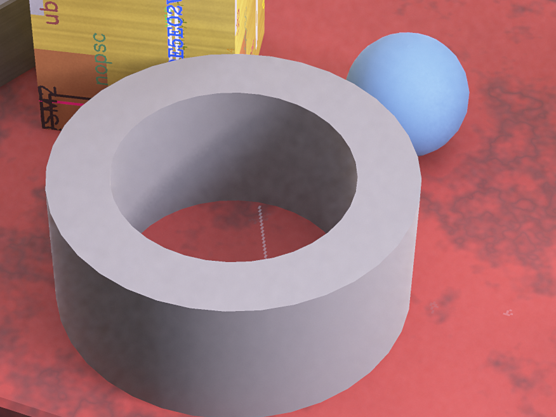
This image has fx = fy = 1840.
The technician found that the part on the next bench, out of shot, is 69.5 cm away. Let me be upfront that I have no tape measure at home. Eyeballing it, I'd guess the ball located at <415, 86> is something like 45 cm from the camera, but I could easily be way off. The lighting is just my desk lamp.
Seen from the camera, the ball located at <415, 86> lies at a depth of 61.1 cm.
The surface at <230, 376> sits 54.3 cm from the camera.
